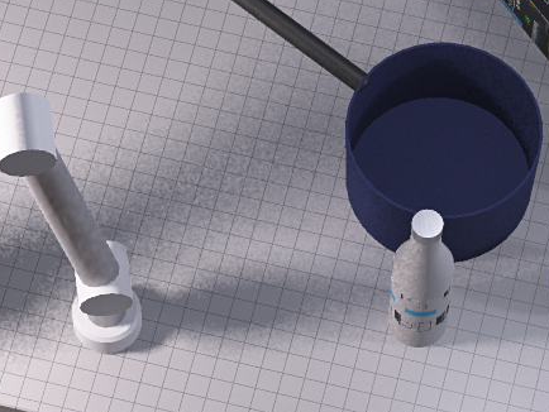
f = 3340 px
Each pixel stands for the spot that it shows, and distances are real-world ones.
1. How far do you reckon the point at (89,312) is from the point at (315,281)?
0.26 metres
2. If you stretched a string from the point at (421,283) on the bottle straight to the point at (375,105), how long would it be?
0.28 metres
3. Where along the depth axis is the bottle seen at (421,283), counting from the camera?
3.27 metres
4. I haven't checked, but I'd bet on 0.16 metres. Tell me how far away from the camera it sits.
3.27 metres
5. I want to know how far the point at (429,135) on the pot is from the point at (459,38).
0.12 metres
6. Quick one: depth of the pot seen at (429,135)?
3.5 metres
